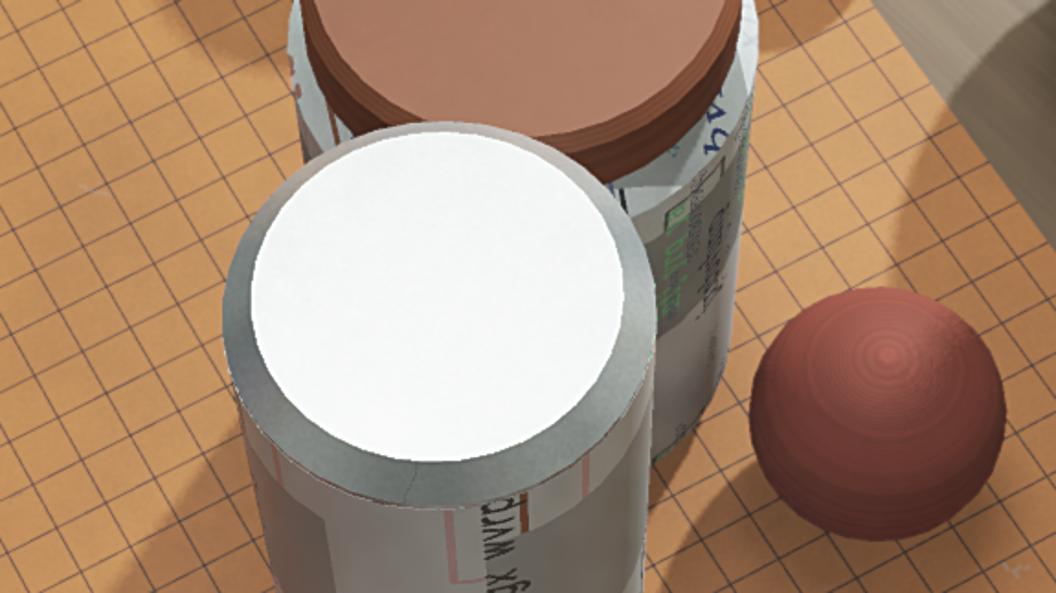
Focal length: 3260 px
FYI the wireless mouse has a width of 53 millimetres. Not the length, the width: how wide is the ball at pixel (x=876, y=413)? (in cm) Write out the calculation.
Depth: about 50.1 cm
Edges: (786, 503), (967, 323)
Apparent size = sqrt((967 - 786)^2 + (503 - 323)^2) = 255 px
True size = depth * apparent size / focal length = 50.1 * 255 / 3260 = 3.9 cm
